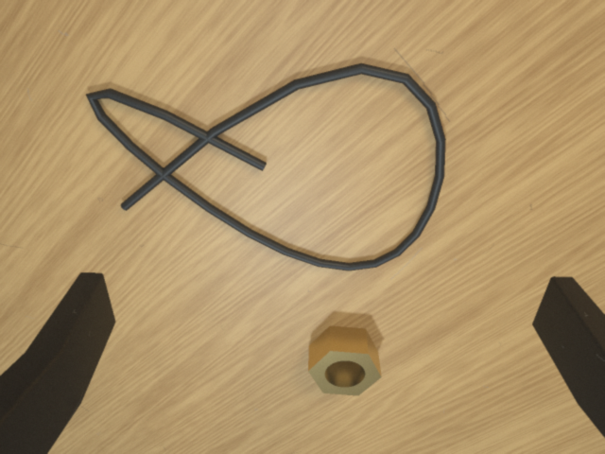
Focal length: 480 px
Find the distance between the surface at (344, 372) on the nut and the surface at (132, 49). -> 21.9 cm
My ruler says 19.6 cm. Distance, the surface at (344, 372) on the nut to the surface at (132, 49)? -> 19.6 cm
